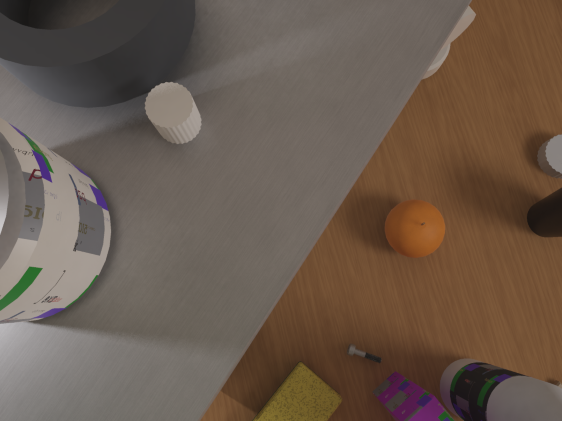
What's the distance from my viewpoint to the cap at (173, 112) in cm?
~24.2 cm
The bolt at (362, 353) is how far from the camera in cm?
~64.3 cm
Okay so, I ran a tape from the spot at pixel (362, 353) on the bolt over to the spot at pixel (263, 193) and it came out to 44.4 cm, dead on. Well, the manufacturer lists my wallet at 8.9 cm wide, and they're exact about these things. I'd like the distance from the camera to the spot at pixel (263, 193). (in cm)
~26.1 cm
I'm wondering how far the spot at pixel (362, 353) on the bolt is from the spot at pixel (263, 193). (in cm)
44.4 cm
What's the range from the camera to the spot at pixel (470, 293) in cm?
~66.8 cm
